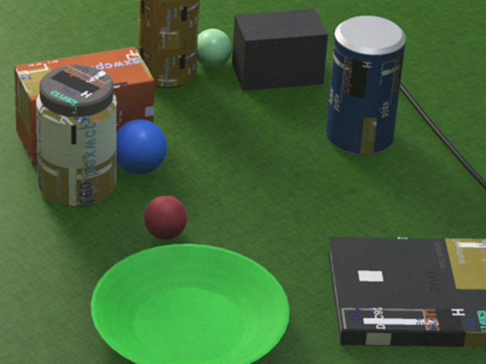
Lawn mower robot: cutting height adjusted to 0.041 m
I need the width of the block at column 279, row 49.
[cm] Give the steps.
Depth: about 171.1 cm
Edges: (232, 53), (326, 46)
Apparent size = sqrt((326 - 232)^2 + (53 - 46)^2) = 94 px
Focal length: about 1690 px
Actual size = depth * apparent size / focal length = 171.1 * 94 / 1690 = 9.5 cm
